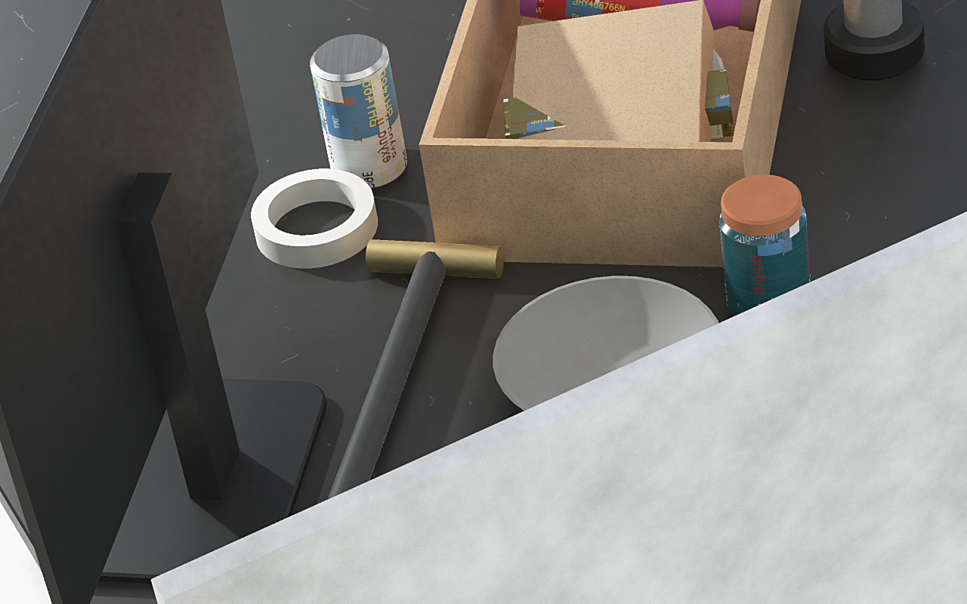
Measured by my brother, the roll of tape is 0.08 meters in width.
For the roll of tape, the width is 0.08 meters.
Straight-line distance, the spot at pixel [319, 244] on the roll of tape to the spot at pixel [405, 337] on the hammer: 0.12 meters.
